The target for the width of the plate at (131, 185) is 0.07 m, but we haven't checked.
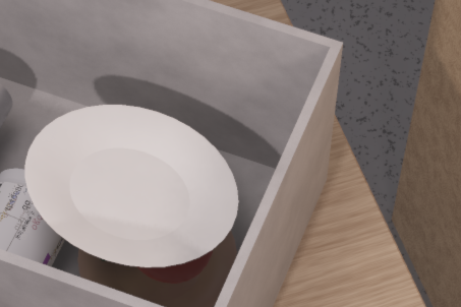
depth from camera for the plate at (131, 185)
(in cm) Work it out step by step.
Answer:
Actual size ≈ 18.6 cm
Edge pixels: (31, 147), (232, 224)
Size in the image = sqrt((232 - 31)^2 + (224 - 147)^2) = 215 px
Focal length ≈ 1500 px
Distance = focal length * actual size / size in the image = 1500 * 18.6 / 215 = 129.8 cm
